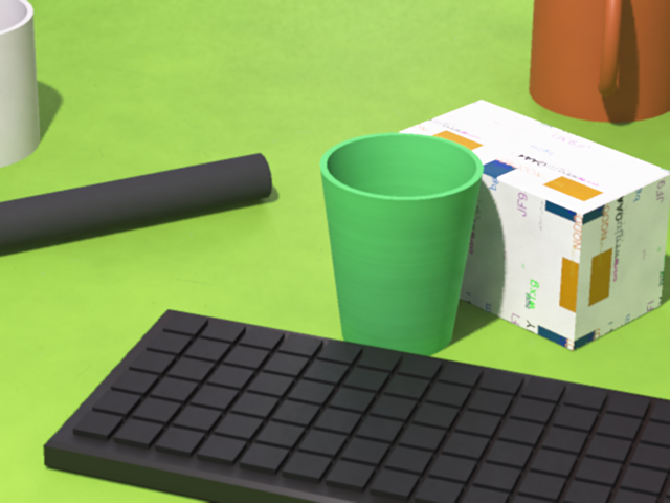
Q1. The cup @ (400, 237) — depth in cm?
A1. 96.6 centimeters

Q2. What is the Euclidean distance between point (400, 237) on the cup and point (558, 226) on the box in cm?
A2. 7.9 centimeters

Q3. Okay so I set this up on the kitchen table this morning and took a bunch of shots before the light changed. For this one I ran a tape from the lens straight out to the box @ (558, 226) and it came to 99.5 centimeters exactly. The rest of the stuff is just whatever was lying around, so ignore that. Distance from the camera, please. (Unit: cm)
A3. 99.5 centimeters

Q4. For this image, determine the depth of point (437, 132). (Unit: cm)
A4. 106.2 centimeters

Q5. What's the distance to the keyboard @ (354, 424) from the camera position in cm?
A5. 91.9 centimeters

